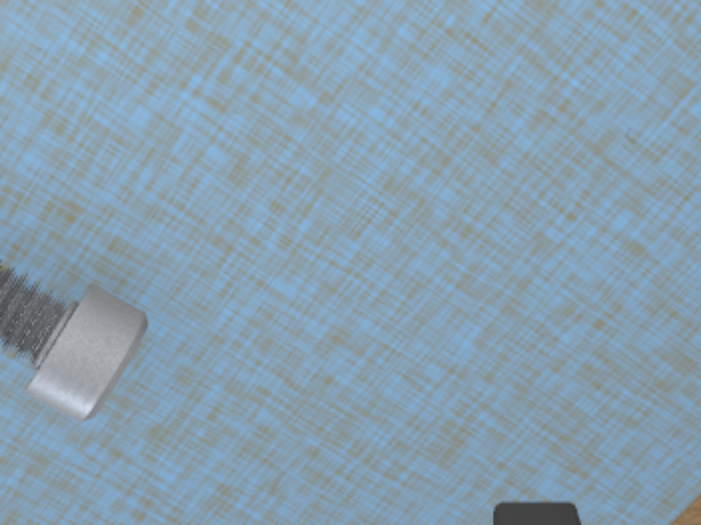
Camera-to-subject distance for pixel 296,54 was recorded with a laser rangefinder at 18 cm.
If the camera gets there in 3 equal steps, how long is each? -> 6 cm
